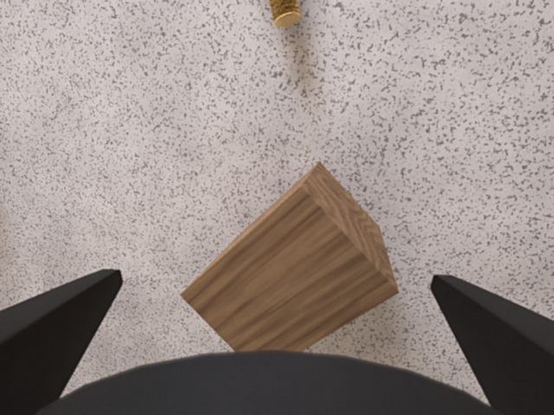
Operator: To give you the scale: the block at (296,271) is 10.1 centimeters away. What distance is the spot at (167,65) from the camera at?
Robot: 15.7 centimeters
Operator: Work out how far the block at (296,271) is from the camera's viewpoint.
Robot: 10.1 centimeters
